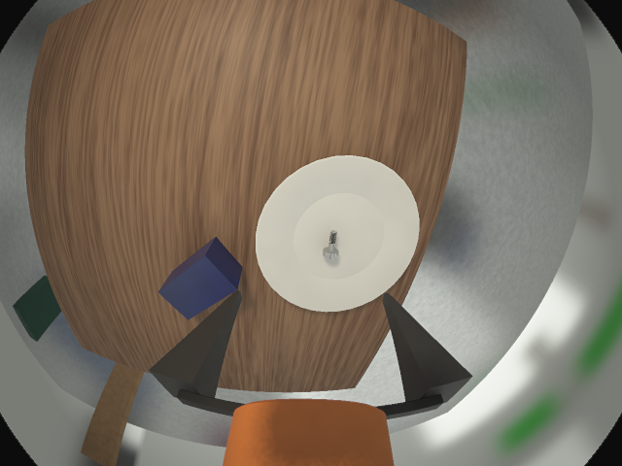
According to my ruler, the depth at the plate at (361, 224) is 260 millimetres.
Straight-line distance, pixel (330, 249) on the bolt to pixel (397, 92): 200 millimetres.
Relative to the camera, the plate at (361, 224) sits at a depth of 260 millimetres.
